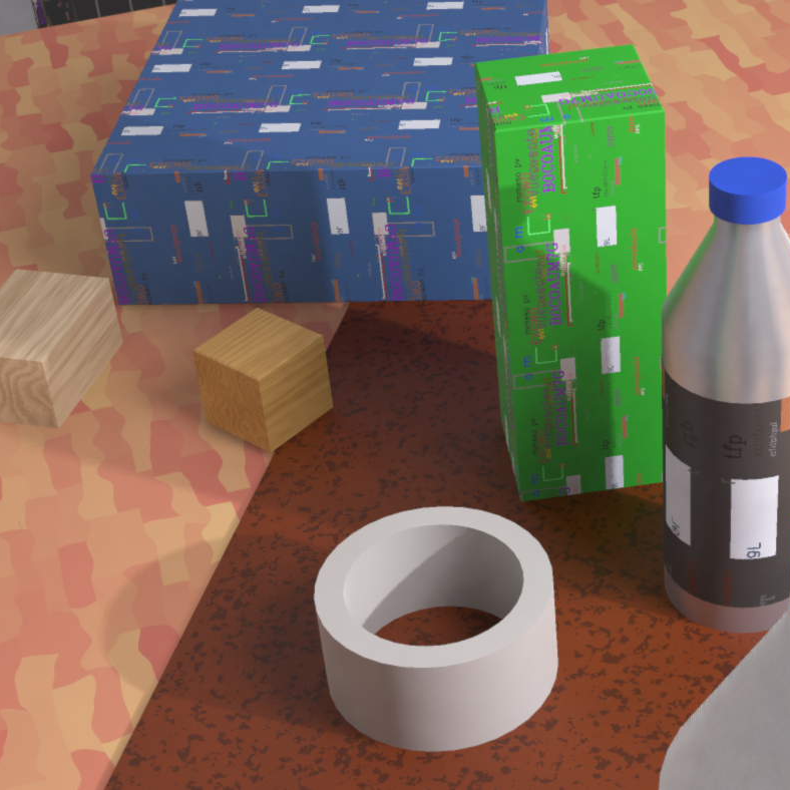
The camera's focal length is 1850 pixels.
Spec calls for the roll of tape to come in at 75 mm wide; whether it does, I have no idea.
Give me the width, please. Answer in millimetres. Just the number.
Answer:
96
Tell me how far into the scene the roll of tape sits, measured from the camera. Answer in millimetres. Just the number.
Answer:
738
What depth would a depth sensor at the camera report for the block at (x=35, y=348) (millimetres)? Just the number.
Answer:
951
